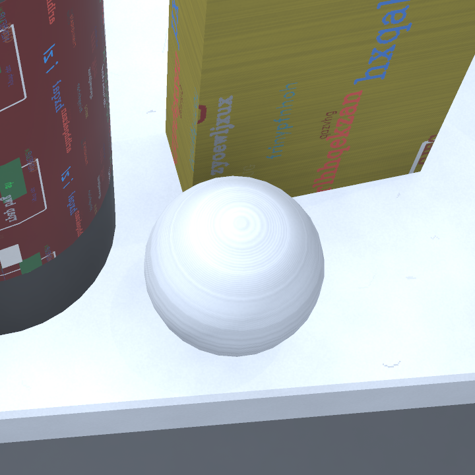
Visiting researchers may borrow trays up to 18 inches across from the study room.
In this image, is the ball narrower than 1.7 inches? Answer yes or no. no
